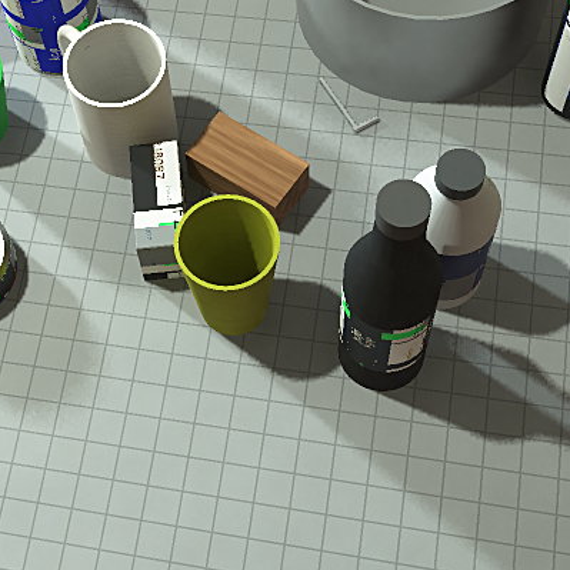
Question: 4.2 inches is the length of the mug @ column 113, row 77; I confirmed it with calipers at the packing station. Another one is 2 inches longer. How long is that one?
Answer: 6.2 inches

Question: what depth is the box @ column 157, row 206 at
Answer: ~39.4 inches

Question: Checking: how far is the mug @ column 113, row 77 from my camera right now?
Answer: ~42.7 inches

